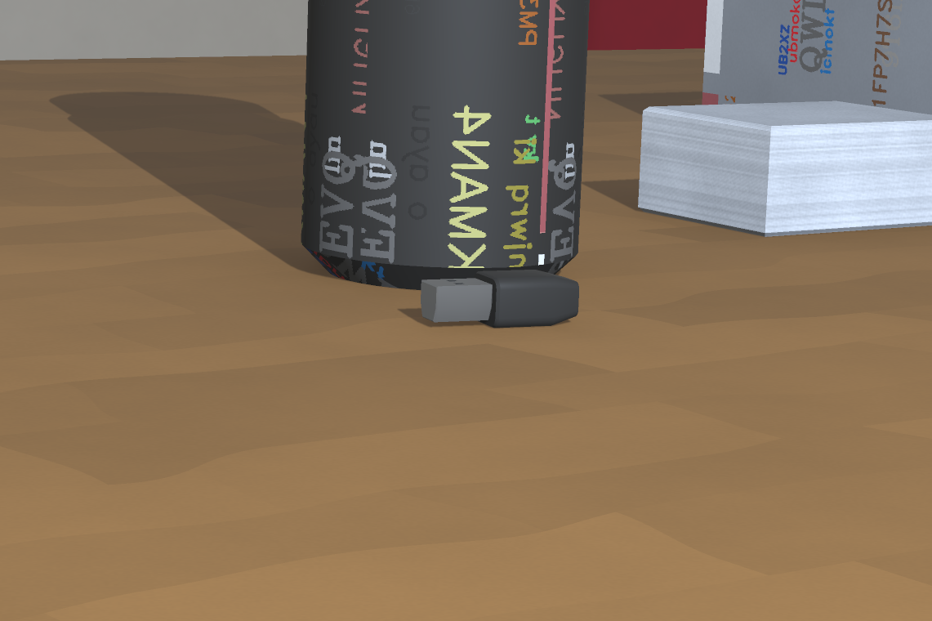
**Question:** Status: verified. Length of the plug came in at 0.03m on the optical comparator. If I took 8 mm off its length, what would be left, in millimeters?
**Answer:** 22

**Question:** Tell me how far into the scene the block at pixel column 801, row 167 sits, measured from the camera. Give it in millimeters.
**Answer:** 663

